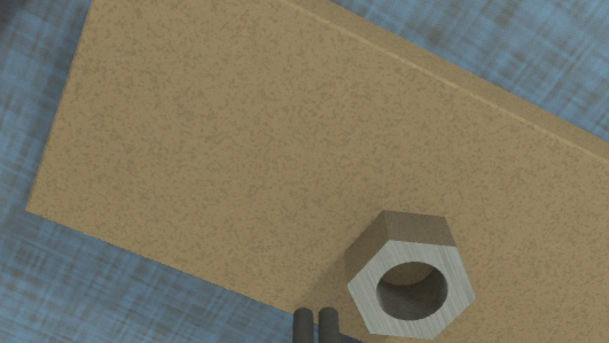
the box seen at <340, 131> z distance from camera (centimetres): 16.2
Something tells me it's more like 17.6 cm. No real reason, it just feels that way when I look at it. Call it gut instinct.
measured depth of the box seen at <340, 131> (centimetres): 16.2
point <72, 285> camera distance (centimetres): 23.1
